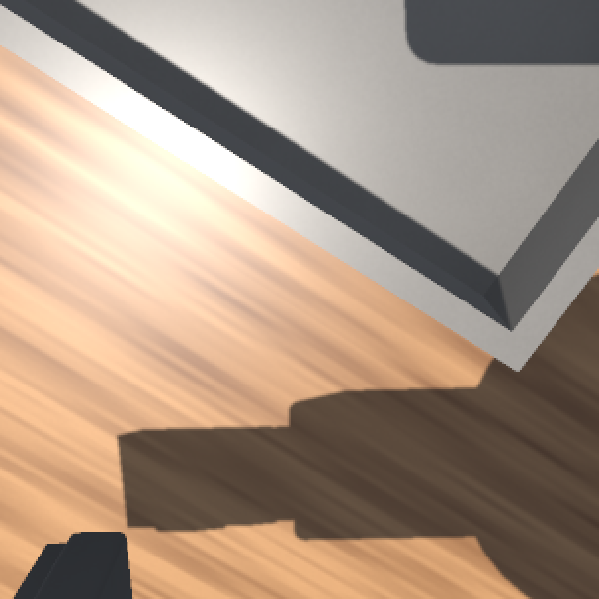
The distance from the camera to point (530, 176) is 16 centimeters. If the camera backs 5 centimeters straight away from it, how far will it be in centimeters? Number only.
21
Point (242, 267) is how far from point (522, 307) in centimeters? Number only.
6.5
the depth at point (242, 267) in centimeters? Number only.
17.2
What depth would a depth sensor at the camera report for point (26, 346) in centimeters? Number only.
17.9
